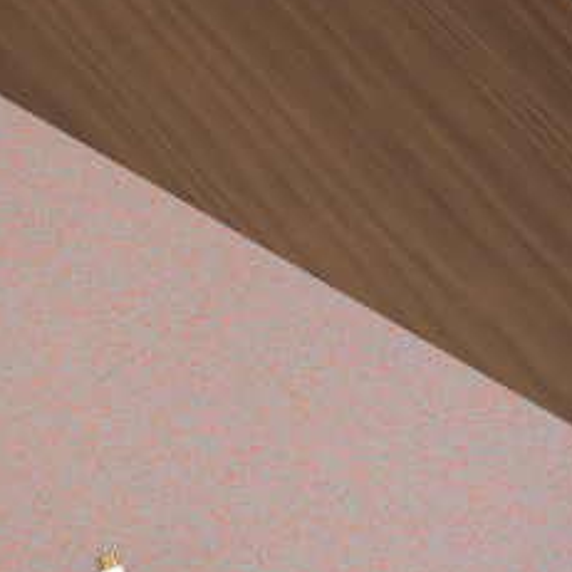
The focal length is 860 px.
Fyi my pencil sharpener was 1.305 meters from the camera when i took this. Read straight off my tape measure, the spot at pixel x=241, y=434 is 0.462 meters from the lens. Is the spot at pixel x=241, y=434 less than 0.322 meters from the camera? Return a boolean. False
